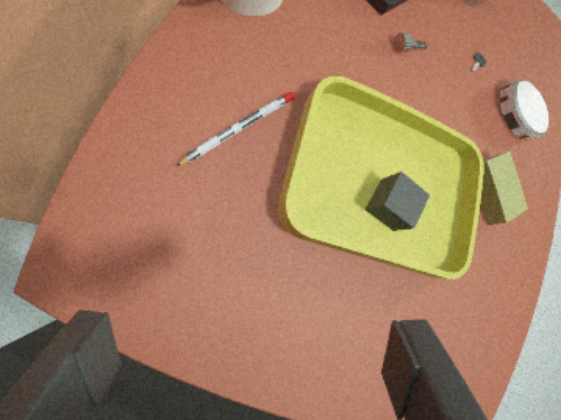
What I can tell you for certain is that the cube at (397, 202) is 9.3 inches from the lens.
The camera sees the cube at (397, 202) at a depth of 9.3 inches.
